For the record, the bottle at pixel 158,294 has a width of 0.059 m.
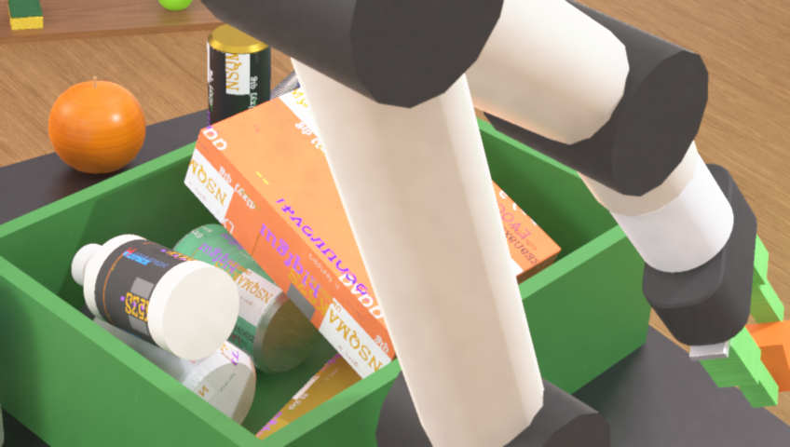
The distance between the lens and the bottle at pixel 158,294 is 0.989 m.
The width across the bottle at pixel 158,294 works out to 0.059 m.
